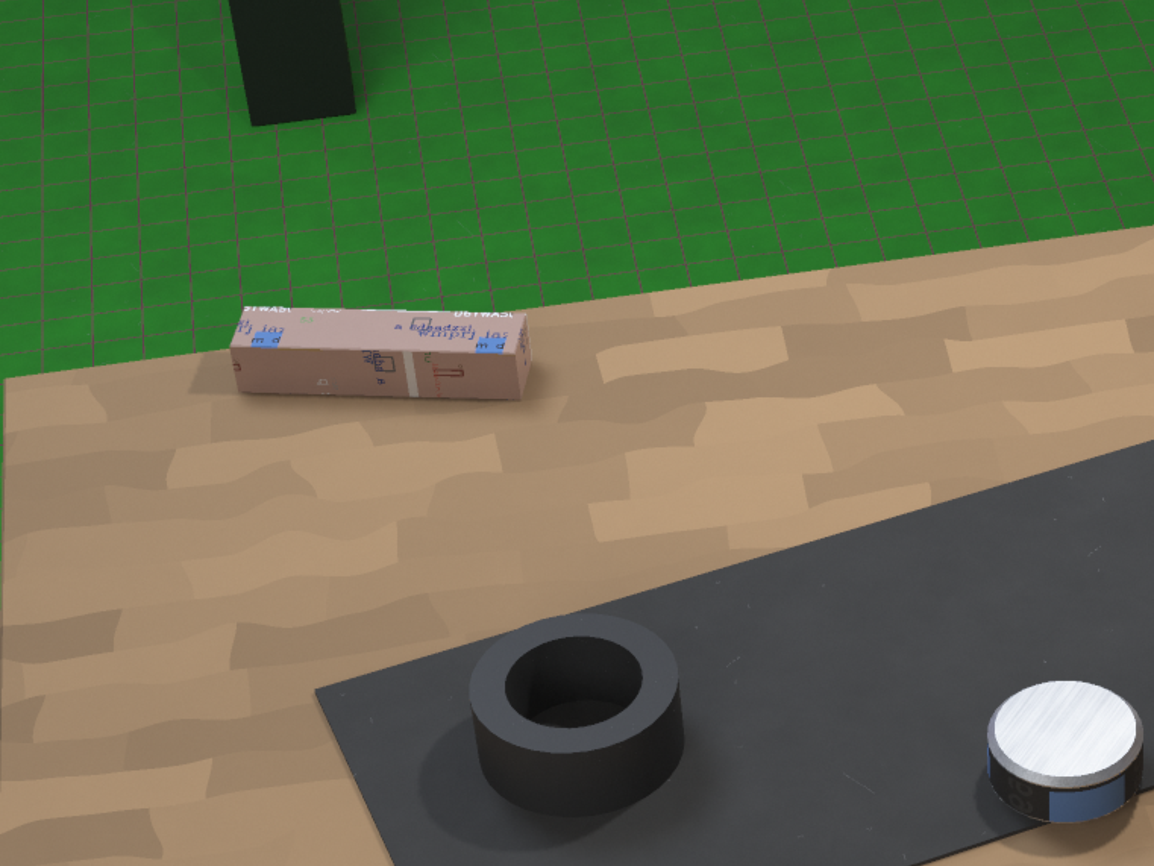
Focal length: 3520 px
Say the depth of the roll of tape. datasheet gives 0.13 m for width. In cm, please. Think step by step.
Physical span = 13.0 cm (from the question)
Edge pixels: (474, 726), (679, 704)
Span in pixels = √((679 − 474)² + (726 − 704)²) = 206 px
Depth = focal length × physical span / span in pixels = 3520 × 13.0 / 206 = 222.1 cm
